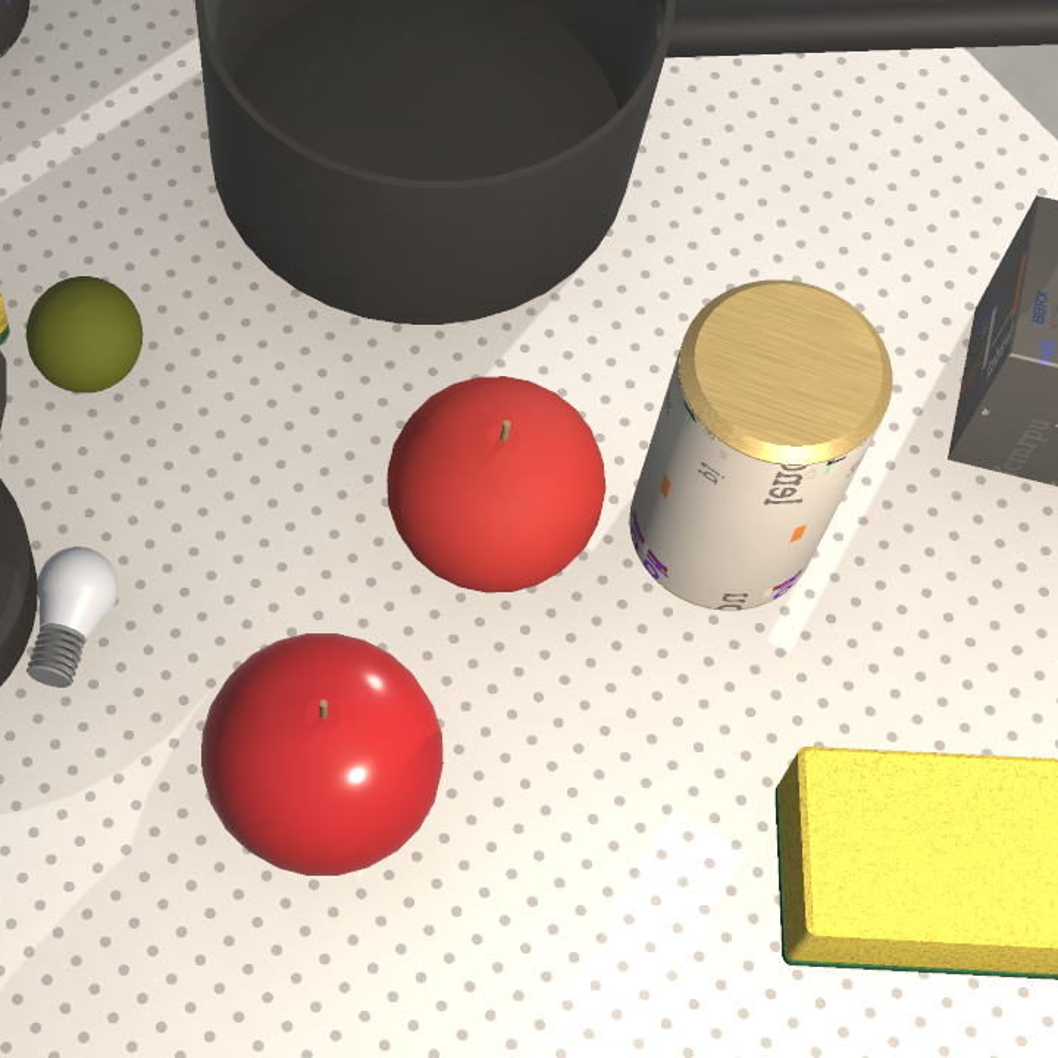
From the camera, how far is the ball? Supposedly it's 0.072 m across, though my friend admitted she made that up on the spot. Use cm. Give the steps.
Actual size ≈ 4.1 cm
Edge pixels: (43, 294), (124, 375)
Size in the image = √((124 - 43)² + (375 - 294)²) = 115 px
Focal length ≈ 2230 px
Depth = focal length × actual size / size in the image = 2230 × 4.1 / 115 = 79.5 cm
